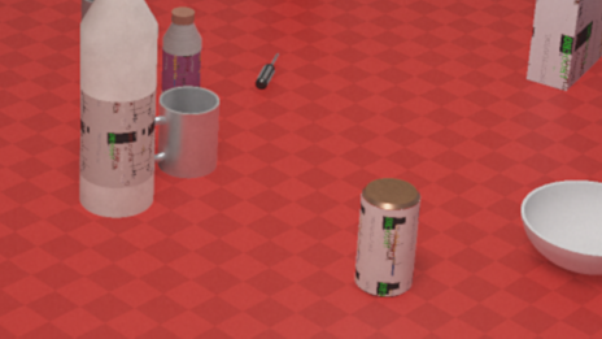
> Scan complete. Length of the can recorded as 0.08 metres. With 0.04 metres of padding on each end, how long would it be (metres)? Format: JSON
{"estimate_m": 0.16}
